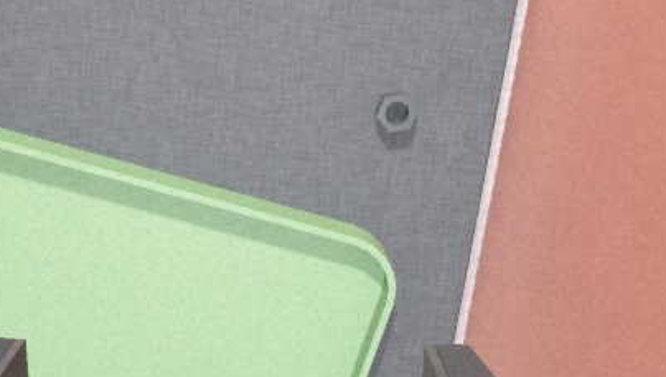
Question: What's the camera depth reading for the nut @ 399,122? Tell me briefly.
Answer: Roughly 38.5 cm from the viewpoint.

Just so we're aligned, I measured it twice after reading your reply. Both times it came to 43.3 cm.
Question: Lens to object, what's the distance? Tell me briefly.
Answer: Depth: 43.3 cm.

